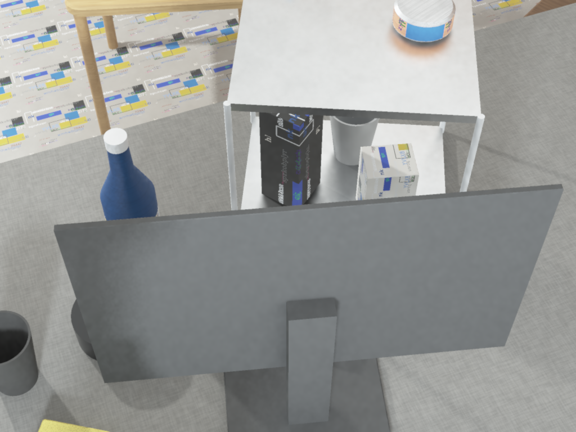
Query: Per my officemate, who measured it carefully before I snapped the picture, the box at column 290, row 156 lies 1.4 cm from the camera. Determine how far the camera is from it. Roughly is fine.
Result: That 1.4 cm doesn't fit this picture. I'd estimate 1.4 m.
